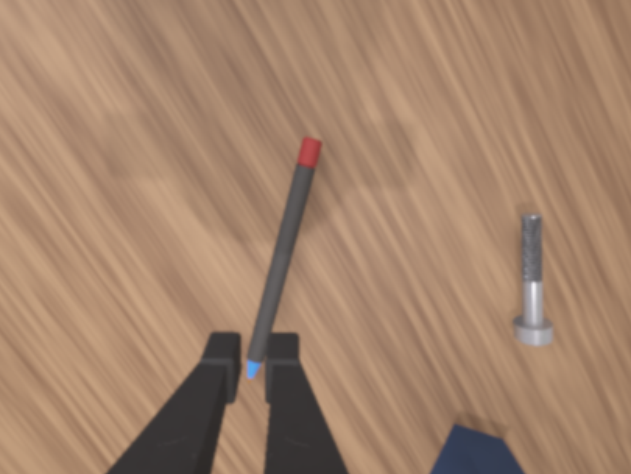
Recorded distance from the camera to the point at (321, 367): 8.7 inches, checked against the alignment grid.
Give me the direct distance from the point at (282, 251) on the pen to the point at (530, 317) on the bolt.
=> About 5 inches
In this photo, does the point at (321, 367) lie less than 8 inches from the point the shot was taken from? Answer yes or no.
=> No
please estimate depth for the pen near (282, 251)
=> About 7.7 inches
